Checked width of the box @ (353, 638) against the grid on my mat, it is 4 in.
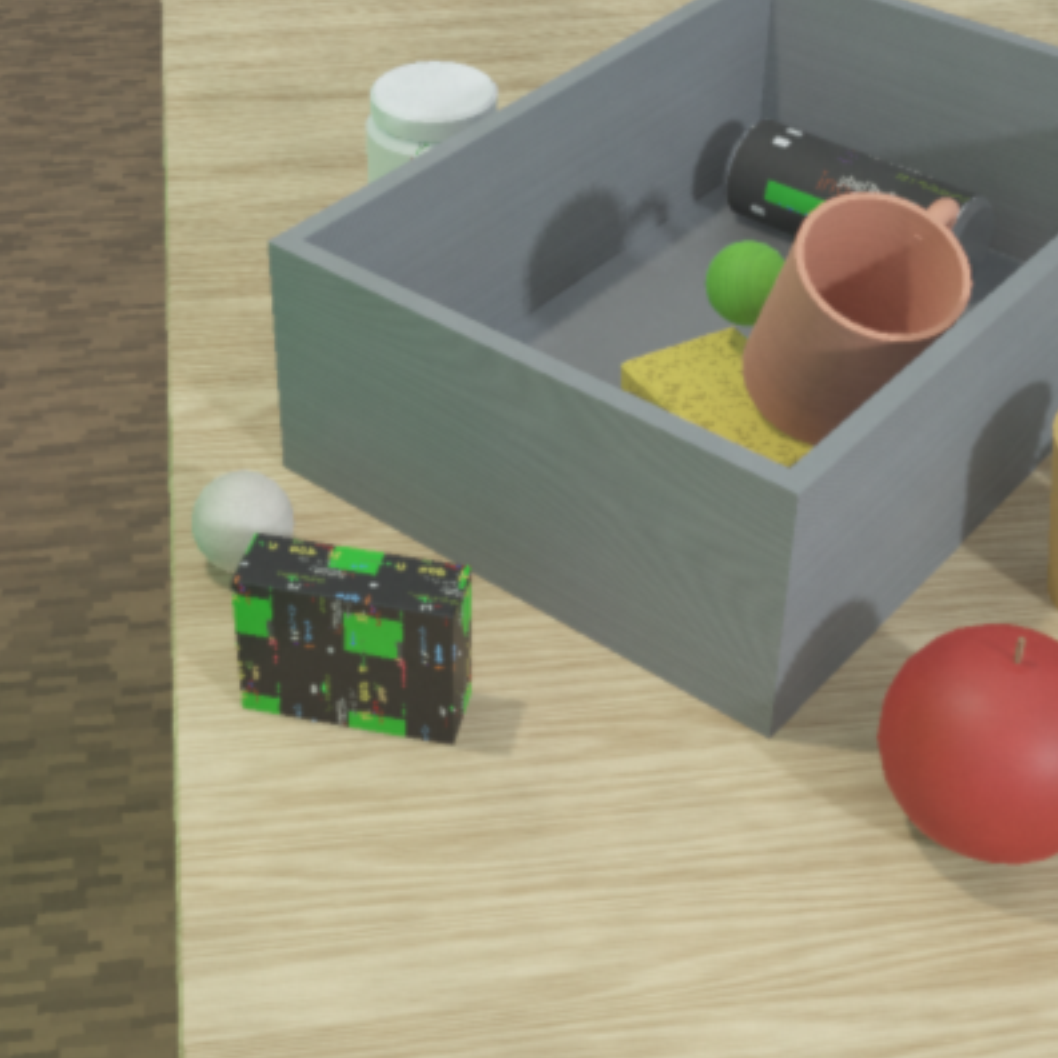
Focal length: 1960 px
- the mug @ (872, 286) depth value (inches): 39
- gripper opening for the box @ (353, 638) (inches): 4
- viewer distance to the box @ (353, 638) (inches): 33
